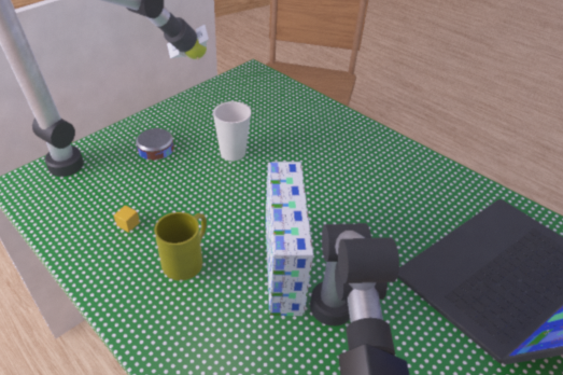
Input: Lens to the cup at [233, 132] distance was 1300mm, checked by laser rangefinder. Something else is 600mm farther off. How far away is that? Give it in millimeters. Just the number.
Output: 1900
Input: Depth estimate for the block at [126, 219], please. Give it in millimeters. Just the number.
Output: 1172
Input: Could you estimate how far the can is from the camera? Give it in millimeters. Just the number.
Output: 1381
